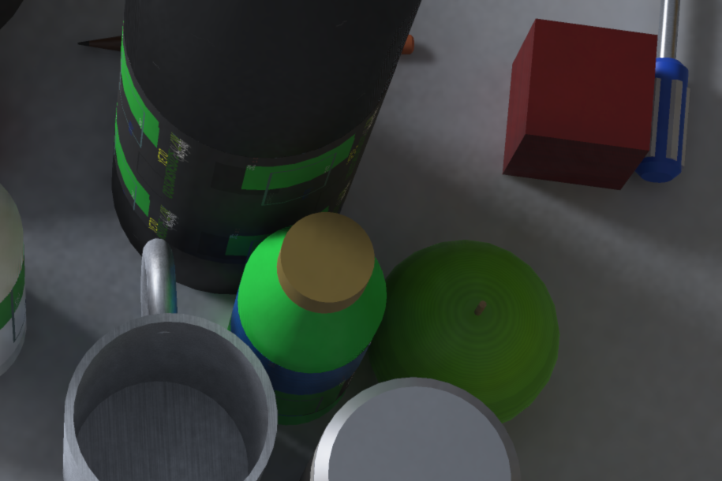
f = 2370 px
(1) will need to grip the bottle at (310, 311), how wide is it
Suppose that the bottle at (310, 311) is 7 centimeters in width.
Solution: 7 centimeters
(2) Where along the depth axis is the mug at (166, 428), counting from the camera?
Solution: 119.6 centimeters
